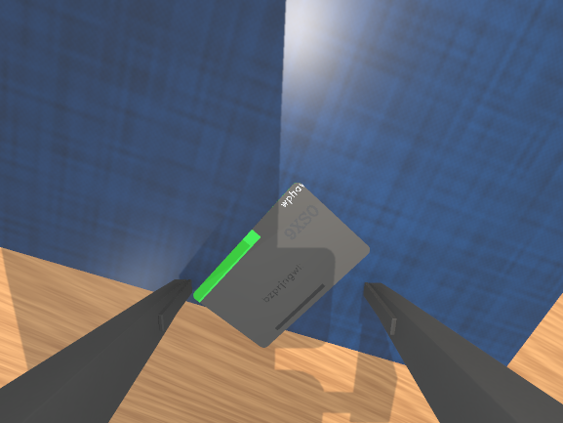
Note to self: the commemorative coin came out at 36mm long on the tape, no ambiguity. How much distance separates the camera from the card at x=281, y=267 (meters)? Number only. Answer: 0.117
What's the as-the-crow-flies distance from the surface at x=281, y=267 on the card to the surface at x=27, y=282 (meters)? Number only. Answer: 0.141
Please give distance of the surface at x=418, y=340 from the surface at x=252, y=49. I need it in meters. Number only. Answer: 0.13
